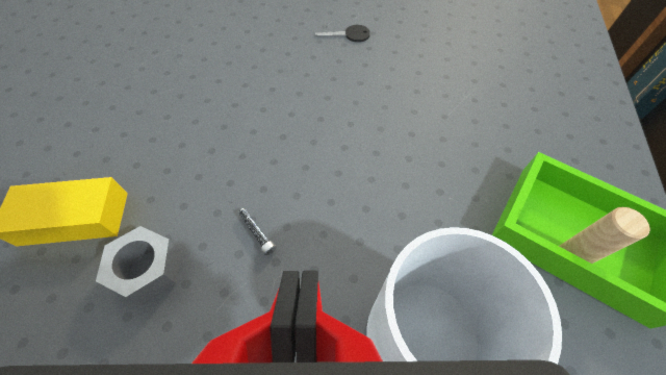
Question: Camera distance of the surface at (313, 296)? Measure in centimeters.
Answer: 10.3

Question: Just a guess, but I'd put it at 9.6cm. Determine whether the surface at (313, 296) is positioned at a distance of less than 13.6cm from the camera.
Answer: yes

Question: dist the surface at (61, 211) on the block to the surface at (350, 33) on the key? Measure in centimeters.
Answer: 29.2

